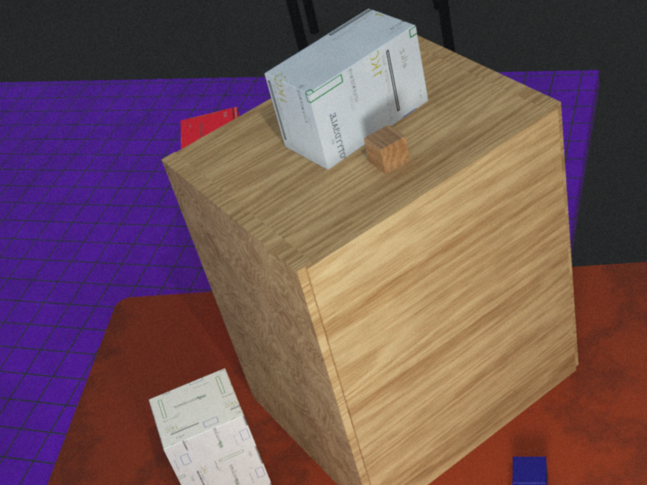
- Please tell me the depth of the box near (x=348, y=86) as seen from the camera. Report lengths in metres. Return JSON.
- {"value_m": 0.82}
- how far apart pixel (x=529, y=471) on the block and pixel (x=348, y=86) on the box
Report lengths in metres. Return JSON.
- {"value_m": 0.396}
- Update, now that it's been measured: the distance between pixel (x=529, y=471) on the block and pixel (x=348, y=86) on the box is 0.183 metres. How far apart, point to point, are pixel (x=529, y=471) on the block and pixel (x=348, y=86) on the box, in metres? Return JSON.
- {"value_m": 0.183}
